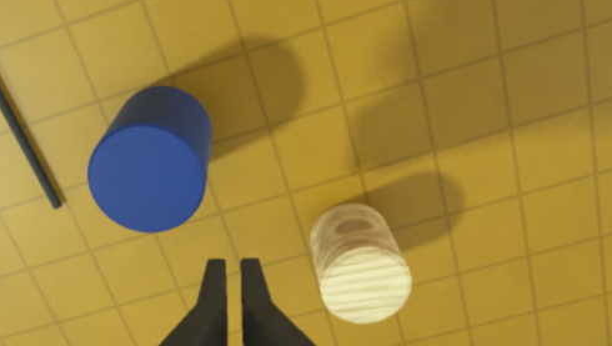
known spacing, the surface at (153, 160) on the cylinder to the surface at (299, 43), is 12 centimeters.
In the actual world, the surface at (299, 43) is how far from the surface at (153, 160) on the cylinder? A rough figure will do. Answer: 12 centimeters
